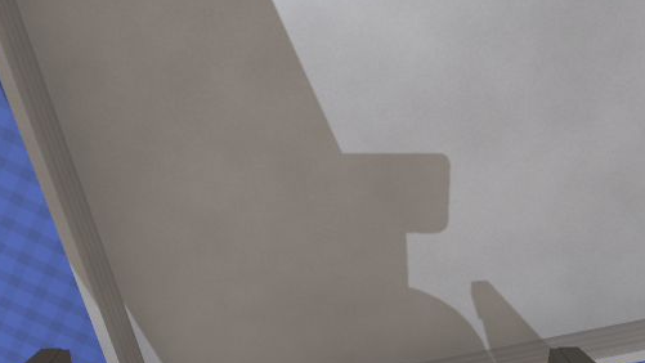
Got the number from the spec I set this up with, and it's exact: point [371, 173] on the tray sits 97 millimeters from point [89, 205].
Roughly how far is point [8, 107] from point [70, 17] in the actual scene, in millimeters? 38 millimeters.
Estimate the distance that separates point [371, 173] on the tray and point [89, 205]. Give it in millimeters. 97 millimeters.
